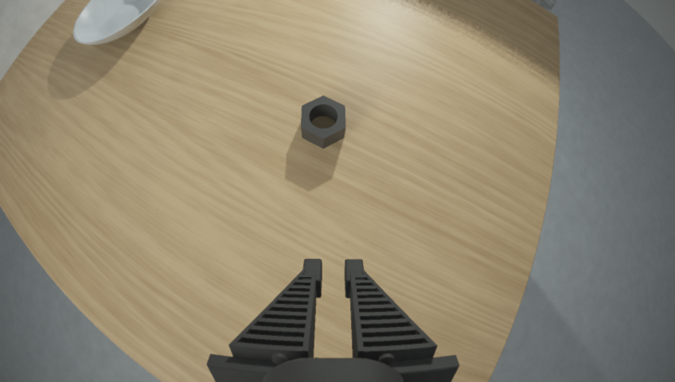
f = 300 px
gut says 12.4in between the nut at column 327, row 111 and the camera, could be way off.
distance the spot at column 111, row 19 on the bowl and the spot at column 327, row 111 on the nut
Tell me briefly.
Around 14.9in.
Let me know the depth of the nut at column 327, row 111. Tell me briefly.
About 10.7in from the camera.
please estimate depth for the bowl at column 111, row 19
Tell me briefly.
12.4in or so.
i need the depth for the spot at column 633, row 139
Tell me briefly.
57.6in from the camera.
